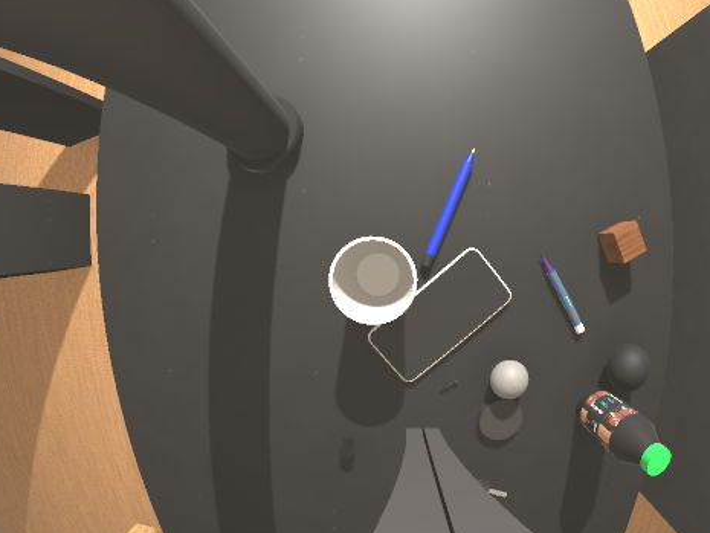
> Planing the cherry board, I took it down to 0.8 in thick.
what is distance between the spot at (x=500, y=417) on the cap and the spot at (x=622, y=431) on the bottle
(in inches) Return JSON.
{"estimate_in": 5.6}
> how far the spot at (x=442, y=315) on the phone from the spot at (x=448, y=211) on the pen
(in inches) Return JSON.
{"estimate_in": 4.3}
